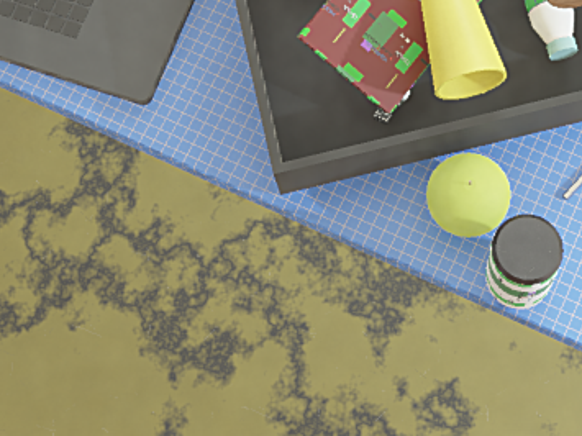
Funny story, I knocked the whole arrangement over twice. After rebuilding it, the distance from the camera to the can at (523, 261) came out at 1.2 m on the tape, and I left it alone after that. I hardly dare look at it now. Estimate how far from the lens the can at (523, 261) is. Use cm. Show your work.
Distance = 120.0 cm (given)
There's nothing to calculate: the depth is 120.0 cm.
